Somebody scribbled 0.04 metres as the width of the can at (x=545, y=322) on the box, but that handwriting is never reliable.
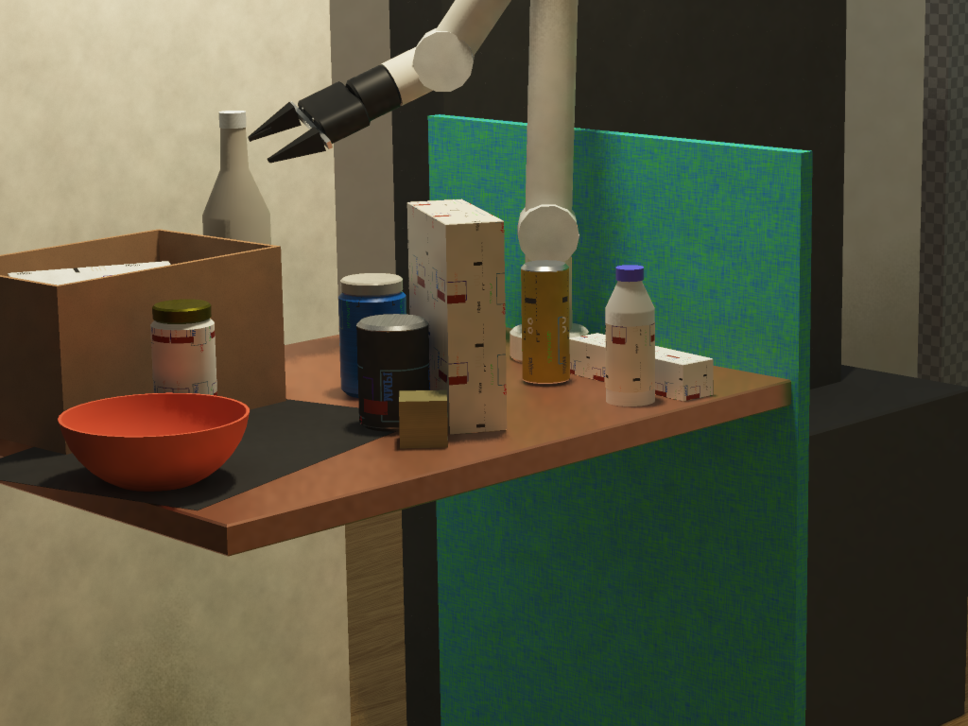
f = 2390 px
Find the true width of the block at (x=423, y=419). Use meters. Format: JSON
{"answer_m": 0.05}

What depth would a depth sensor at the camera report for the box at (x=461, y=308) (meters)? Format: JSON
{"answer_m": 2.41}

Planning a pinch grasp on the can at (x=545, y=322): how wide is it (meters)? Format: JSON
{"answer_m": 0.05}

